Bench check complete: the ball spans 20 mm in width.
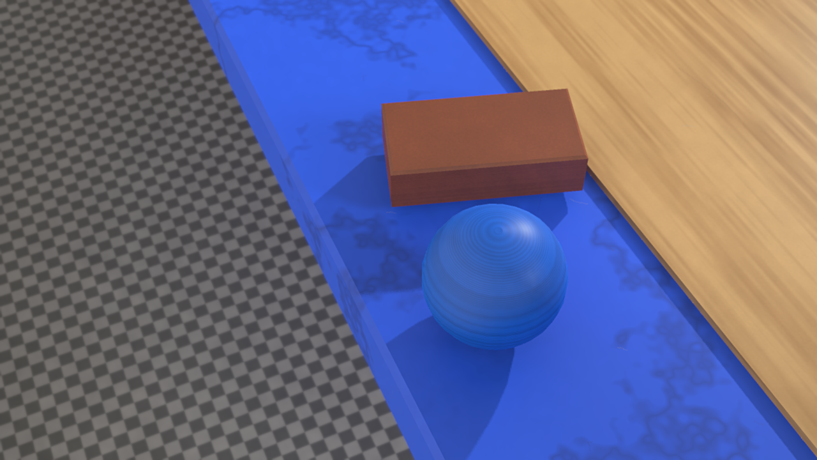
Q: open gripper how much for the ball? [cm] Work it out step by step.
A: True size ≈ 2.0 cm, as given
So the width is 2.0 cm.
